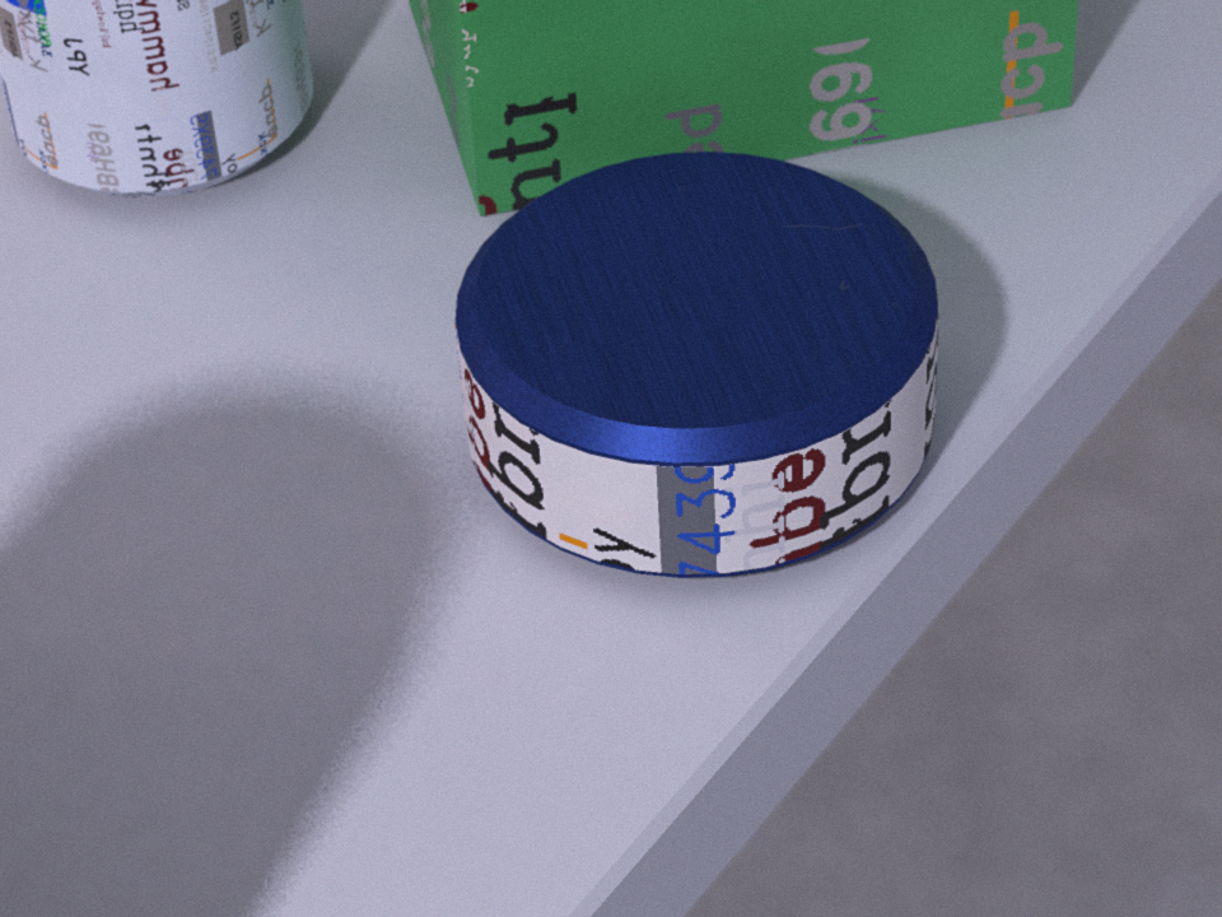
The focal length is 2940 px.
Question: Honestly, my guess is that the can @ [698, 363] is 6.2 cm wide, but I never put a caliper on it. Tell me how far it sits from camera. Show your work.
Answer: True size ≈ 8.2 cm
Edge pixels: (460, 364), (936, 364)
Size in pixels = 936 - 460 = 476 px
Depth = focal length × true size / size in pixels = 2940 × 8.2 / 476 = 50.6 cm
